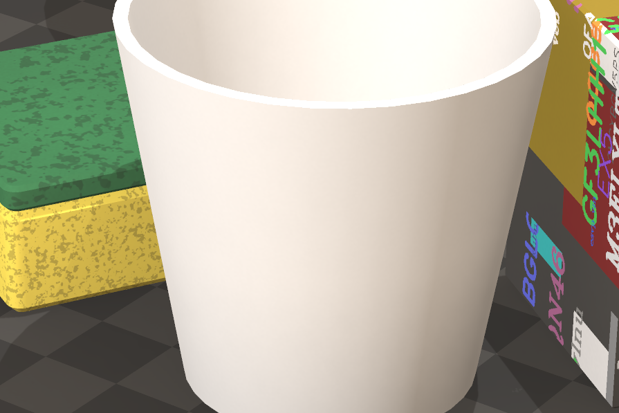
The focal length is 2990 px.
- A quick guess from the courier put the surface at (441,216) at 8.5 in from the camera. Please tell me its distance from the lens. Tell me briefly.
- The range from the camera to the surface at (441,216) is 22.5 in.
